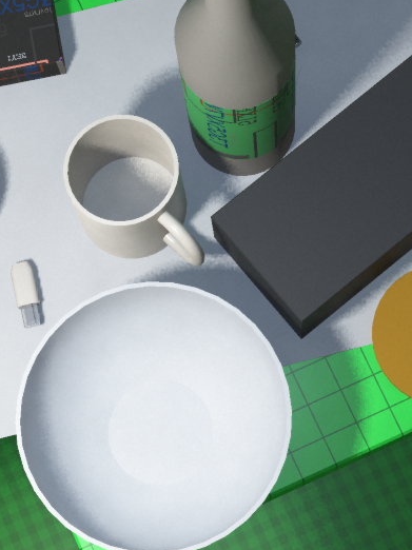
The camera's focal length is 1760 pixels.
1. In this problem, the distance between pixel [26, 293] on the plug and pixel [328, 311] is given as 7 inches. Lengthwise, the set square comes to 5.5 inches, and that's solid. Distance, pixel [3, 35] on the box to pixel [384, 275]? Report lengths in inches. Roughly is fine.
11 inches
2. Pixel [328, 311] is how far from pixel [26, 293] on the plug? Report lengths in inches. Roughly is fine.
7 inches
